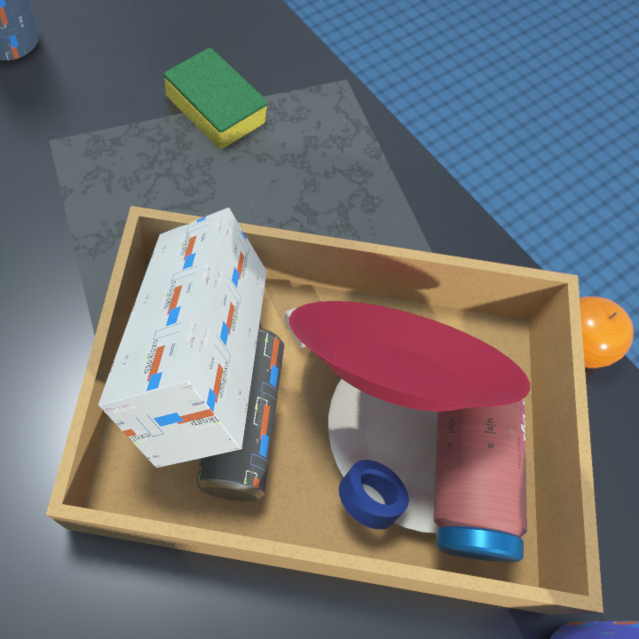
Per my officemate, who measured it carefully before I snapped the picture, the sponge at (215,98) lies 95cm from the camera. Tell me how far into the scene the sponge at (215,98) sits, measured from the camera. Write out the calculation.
Distance from the camera = 95.0 cm (as stated)
There's nothing to calculate: the depth is 95.0 cm.
